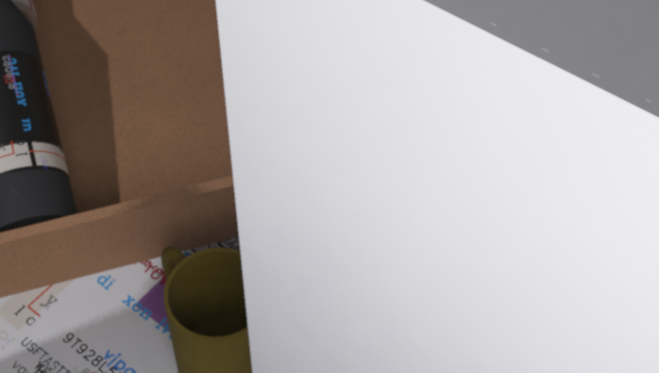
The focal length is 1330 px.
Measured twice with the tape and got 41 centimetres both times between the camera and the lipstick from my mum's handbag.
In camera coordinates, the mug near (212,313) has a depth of 106 centimetres.
